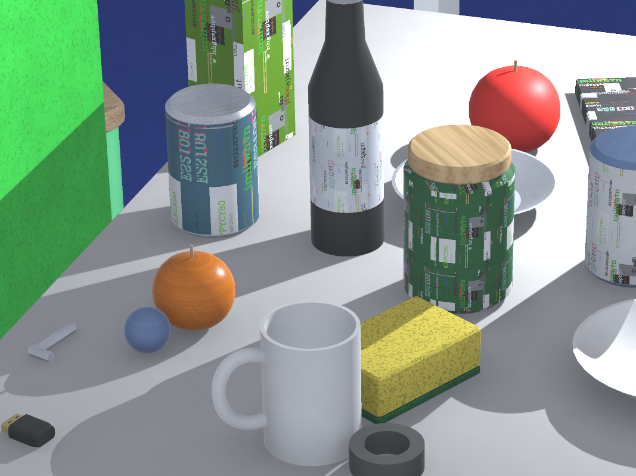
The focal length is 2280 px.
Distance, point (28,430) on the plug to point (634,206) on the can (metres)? roughly 0.5 m
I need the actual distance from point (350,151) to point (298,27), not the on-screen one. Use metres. It's about 0.49 m.
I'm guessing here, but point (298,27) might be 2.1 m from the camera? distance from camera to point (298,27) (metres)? Its depth is about 2.28 m.
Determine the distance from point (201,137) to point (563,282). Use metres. About 0.31 m, straight-line.
